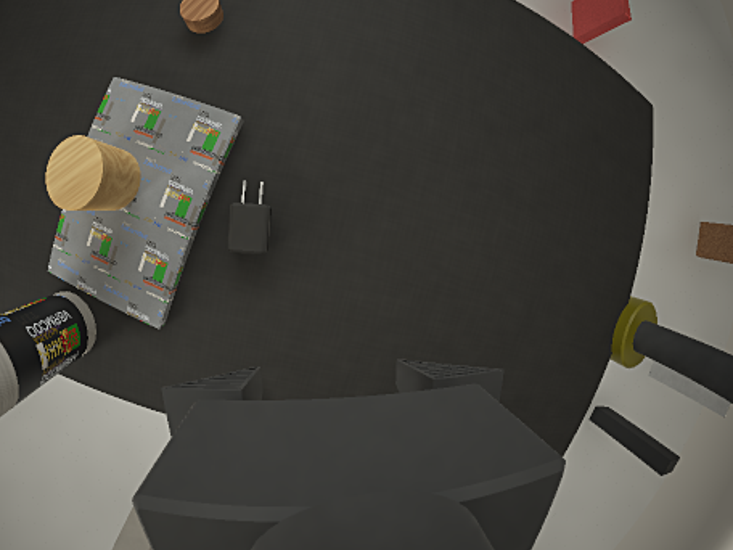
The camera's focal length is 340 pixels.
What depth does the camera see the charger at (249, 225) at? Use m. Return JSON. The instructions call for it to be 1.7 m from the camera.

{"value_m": 0.228}

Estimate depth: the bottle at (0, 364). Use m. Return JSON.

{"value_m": 0.115}

